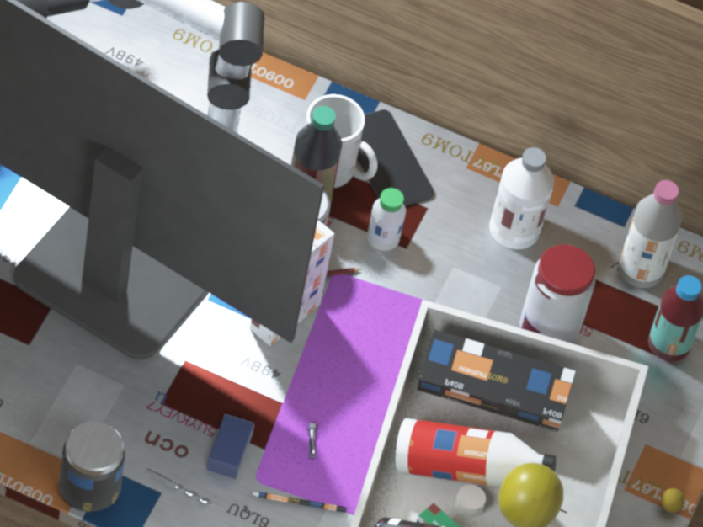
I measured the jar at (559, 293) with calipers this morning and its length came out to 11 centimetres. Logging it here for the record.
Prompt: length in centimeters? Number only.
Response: 11

